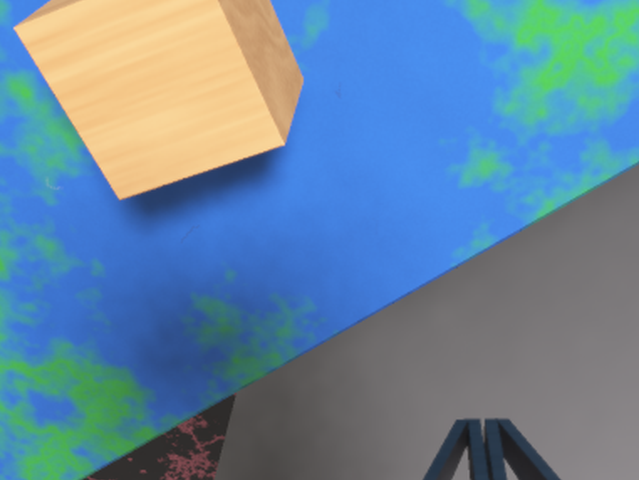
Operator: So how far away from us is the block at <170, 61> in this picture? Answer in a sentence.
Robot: The block at <170, 61> sits about 15.8 cm away.
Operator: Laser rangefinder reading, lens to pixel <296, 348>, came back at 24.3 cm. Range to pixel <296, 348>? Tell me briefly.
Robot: 24.3 cm.
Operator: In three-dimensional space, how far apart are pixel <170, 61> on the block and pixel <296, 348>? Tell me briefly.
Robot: Straight line: 10.9 cm.
